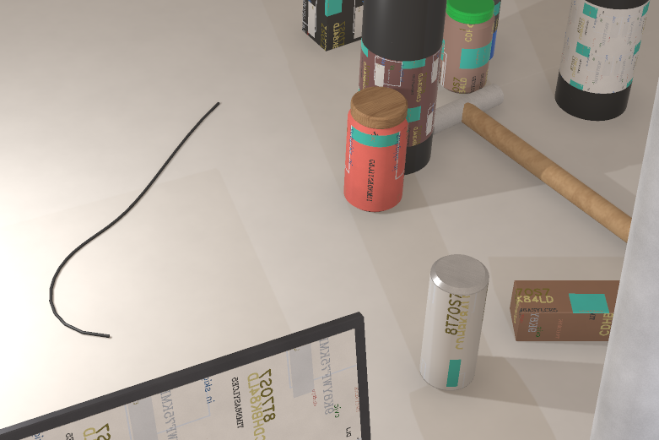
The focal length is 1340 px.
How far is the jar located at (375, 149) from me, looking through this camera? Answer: Approximately 55.4 inches.
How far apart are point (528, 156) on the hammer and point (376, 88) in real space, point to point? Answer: Looks like 8.3 inches.
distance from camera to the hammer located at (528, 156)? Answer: Roughly 59.8 inches.
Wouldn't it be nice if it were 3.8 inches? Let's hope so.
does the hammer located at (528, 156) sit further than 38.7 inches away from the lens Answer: yes
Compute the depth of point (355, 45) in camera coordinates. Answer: Depth: 67.8 inches.
